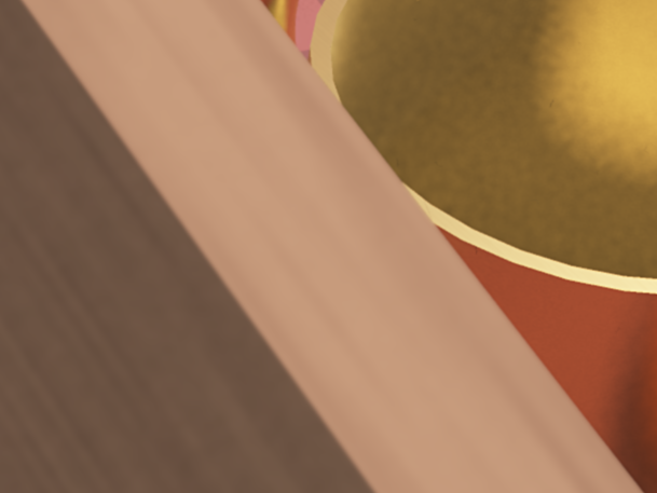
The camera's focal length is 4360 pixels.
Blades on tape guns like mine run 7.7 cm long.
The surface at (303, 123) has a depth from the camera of 36.4 cm.
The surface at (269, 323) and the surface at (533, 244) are 37.1 cm apart.
